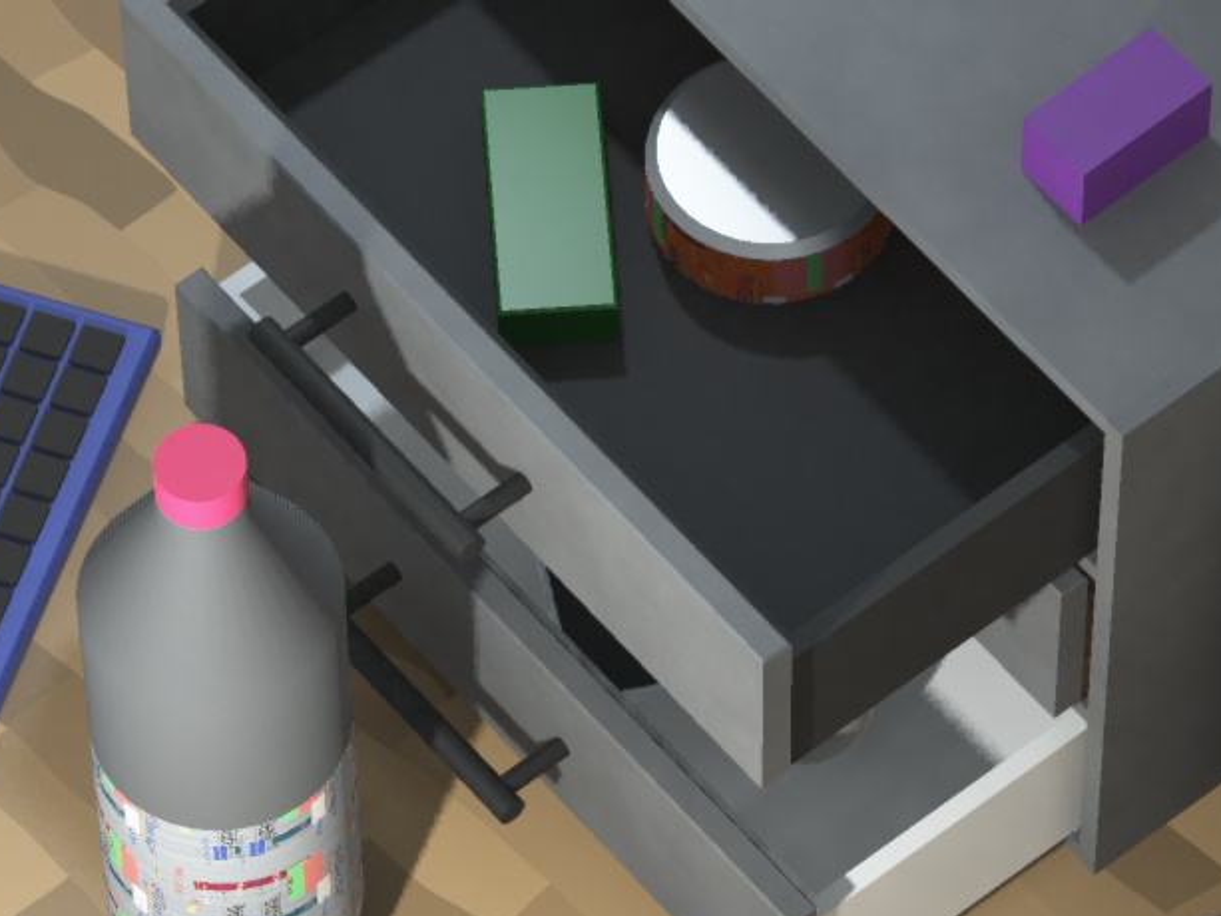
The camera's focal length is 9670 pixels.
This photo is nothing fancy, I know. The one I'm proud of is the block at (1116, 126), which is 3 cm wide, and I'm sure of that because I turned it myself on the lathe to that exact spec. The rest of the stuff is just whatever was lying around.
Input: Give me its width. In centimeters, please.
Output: Using the given value, 3 cm.
